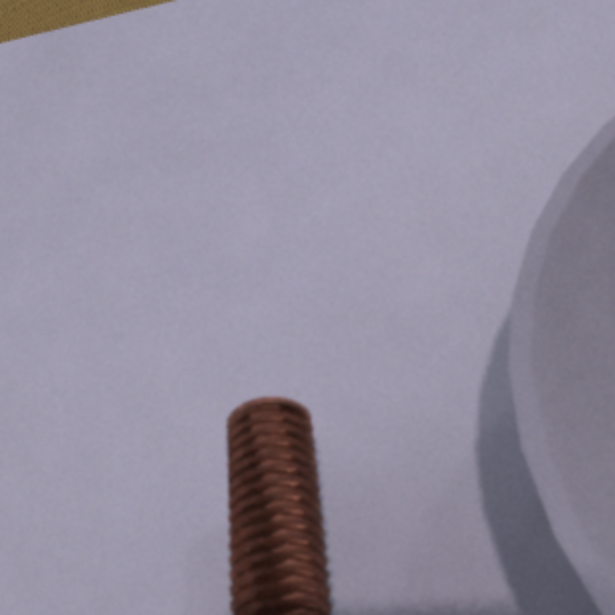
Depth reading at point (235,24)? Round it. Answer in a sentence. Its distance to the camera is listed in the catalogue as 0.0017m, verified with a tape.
It looks closer to 0.3m, so I'd double-check that 0.0017m.

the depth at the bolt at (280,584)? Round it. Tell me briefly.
0.14m or so.

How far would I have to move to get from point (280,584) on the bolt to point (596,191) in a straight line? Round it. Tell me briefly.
Looks like 0.08m.

